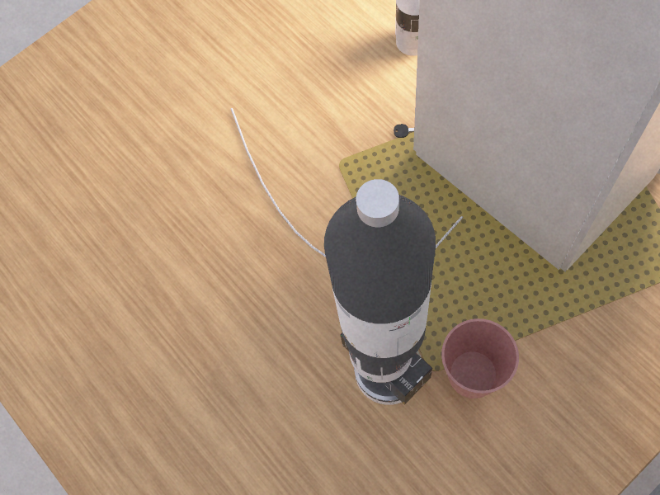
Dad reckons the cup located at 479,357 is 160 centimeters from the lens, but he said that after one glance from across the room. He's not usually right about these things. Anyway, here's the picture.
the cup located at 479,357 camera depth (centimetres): 102
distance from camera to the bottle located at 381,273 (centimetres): 60
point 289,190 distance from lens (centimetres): 114
